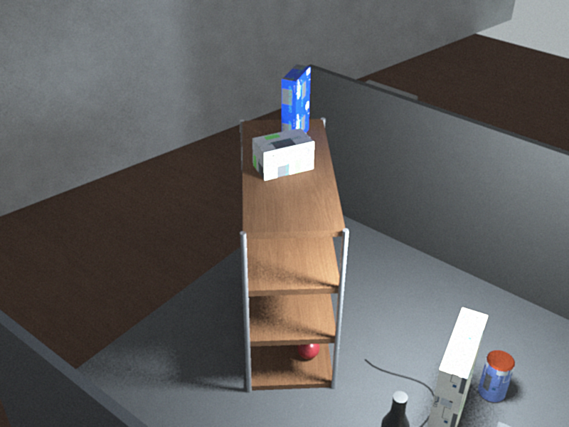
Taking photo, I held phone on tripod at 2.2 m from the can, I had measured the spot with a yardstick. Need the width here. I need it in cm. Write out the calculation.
Depth = 220.0 cm (from the question)
Endpoints: (482, 372), (509, 380)
Size in the image = √((509 − 482)² + (380 − 372)²) = 28 px
Focal length ≈ 680 px
Physical size = depth × size in the image / focal length = 220.0 × 28 / 680 = 9.1 cm
